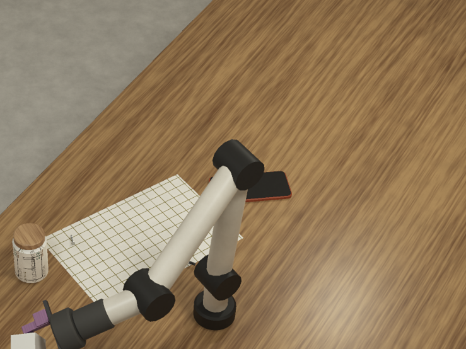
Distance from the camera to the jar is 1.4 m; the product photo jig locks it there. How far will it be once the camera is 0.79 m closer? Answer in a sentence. It works out to 0.61 m.
